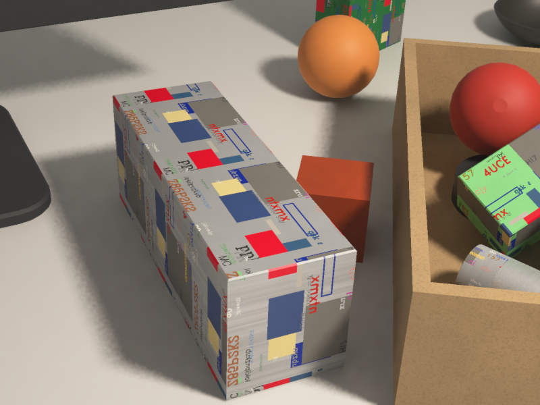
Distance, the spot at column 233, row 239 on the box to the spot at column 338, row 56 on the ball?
301 millimetres
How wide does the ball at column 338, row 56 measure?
64 millimetres
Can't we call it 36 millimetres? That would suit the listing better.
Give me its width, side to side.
64 millimetres
